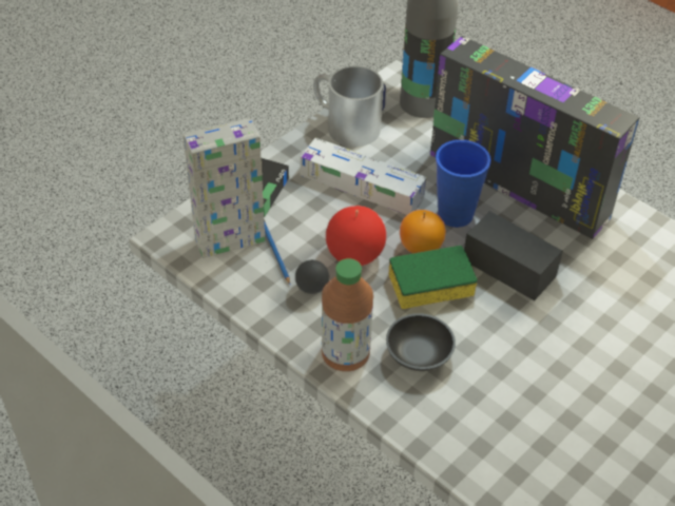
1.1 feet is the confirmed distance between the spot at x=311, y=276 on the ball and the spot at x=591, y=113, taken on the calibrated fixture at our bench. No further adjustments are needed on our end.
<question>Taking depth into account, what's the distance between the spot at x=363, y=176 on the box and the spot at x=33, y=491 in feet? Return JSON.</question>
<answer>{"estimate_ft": 2.4}</answer>
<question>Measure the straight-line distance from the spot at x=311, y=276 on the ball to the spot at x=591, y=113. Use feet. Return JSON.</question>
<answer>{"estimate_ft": 1.1}</answer>
